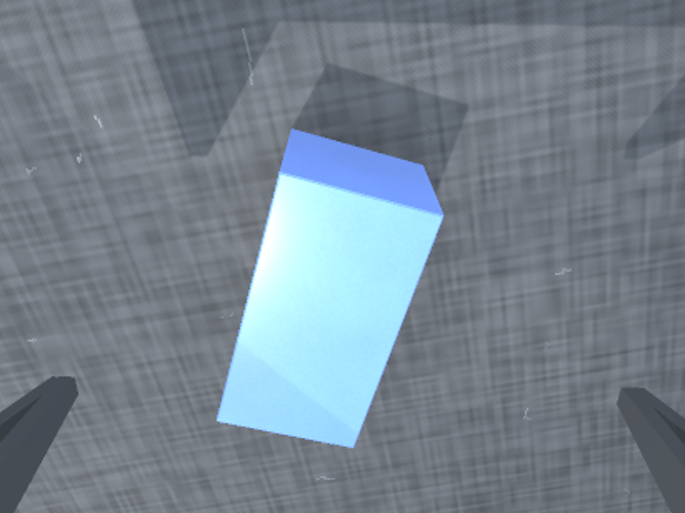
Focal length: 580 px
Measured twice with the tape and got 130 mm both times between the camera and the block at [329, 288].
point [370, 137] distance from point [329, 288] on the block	44 mm
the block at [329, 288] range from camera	130 mm
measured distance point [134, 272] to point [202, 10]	75 mm
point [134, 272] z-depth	167 mm
